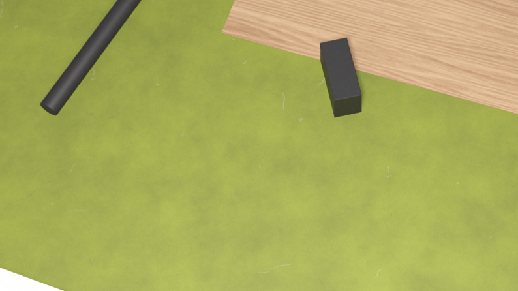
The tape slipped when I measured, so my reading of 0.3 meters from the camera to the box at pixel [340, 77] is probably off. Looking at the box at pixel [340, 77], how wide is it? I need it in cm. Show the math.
Depth ≈ 148.4 cm
Edges: (326, 81), (355, 73)
Apparent size = √((355 - 326)² + (81 - 73)²) = 30 px
Focal length ≈ 1230 px
Actual size = depth × apparent size / focal length = 148.4 × 30 / 1230 = 3.6 cm
